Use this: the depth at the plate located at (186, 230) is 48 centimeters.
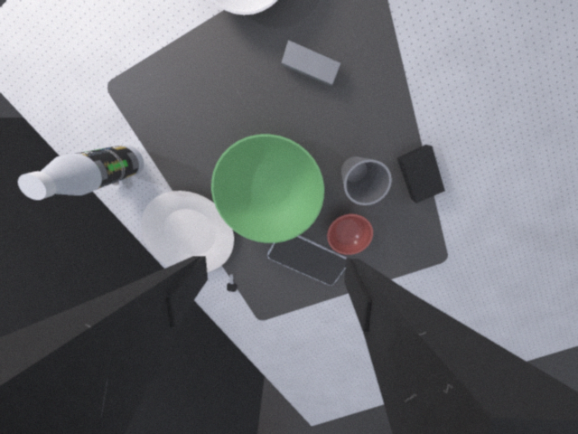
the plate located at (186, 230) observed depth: 48 centimeters
